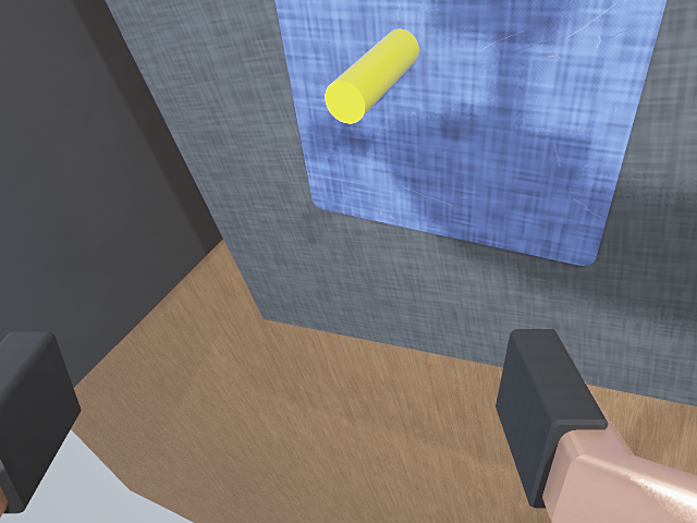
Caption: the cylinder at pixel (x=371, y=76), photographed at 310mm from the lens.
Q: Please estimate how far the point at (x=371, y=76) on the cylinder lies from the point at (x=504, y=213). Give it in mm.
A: 164
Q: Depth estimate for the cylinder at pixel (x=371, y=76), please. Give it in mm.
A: 310
